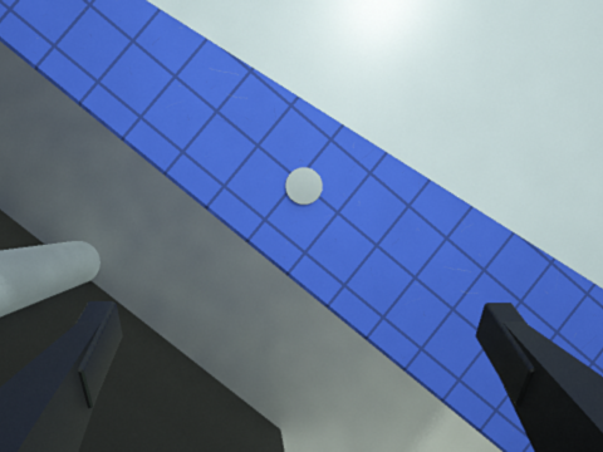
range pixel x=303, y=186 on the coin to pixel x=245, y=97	5.7cm
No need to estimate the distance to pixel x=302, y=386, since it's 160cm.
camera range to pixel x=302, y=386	160cm
